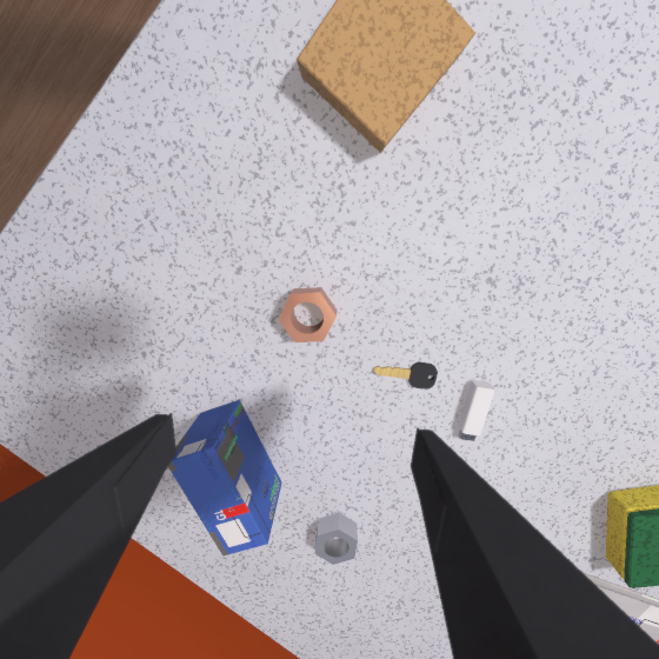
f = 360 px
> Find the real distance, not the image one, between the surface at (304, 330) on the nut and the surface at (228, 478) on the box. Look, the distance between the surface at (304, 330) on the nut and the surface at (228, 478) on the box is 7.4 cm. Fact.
The straight-line distance between the surface at (304, 330) on the nut and the surface at (228, 478) on the box is 7.4 cm.
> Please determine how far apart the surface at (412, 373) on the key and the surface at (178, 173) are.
Straight-line distance, the surface at (412, 373) on the key to the surface at (178, 173): 14.5 cm.
